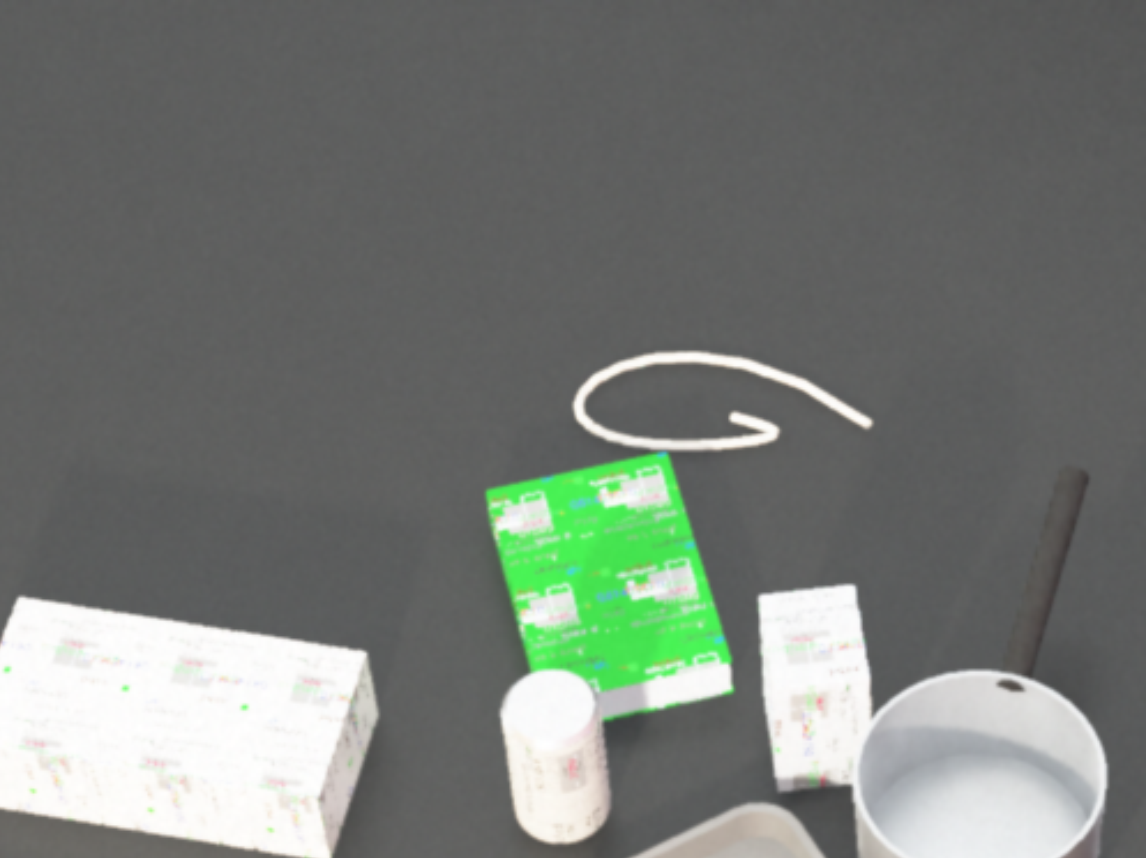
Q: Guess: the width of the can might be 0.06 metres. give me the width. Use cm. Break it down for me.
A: Distance from the camera ≈ 277.9 cm
Edges: (511, 762), (602, 749)
Apparent span = sqrt((602 - 511)^2 + (762 - 749)^2) = 92 px
Focal length ≈ 4120 px
True span = distance from the camera * apparent span / focal length = 277.9 * 92 / 4120 = 6.2 cm
